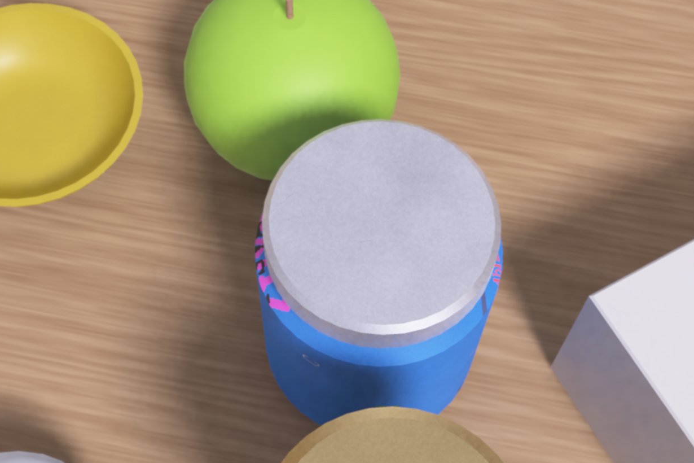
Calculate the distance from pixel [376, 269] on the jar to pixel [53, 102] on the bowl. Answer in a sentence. A string stretched from pixel [376, 269] on the jar to pixel [53, 102] on the bowl would measure 7.5 in.
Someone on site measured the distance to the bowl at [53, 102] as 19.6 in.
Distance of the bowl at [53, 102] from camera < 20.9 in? Yes
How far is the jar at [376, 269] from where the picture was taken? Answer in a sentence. The camera sees the jar at [376, 269] at a depth of 13.9 in.
